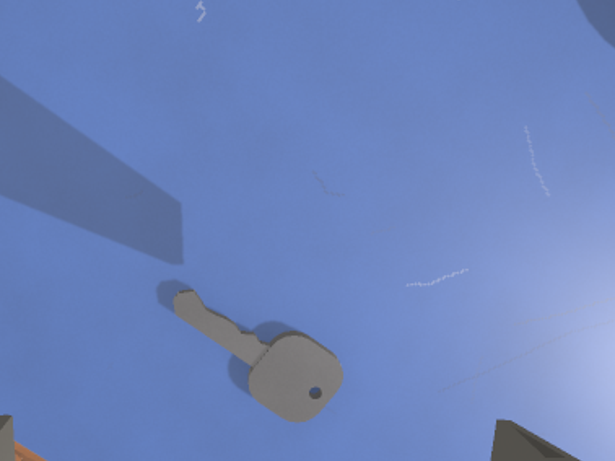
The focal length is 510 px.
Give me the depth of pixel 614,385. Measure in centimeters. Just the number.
17.6
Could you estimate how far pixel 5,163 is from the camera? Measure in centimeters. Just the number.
12.6
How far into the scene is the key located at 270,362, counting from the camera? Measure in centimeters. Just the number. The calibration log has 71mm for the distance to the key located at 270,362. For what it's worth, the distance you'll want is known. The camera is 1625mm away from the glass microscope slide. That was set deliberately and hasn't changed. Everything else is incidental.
7.1
